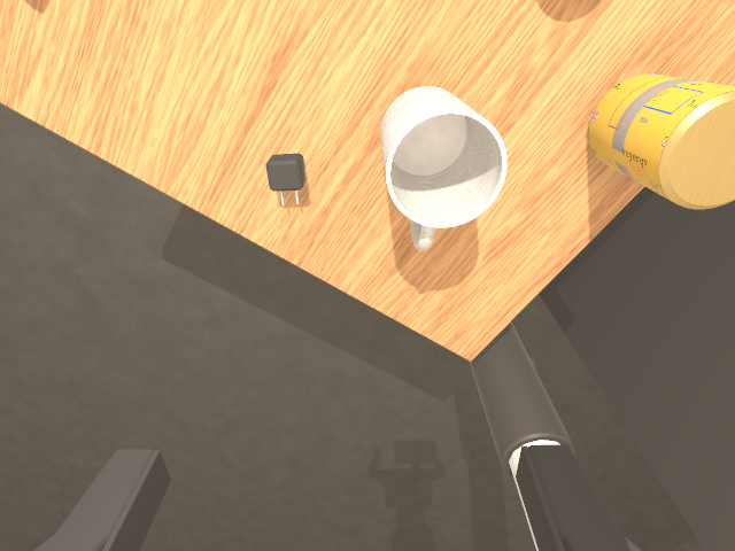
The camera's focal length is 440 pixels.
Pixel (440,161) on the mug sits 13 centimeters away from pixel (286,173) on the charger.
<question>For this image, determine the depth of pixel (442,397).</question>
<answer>133.4 centimeters.</answer>
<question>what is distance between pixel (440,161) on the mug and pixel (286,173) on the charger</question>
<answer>13 centimeters.</answer>
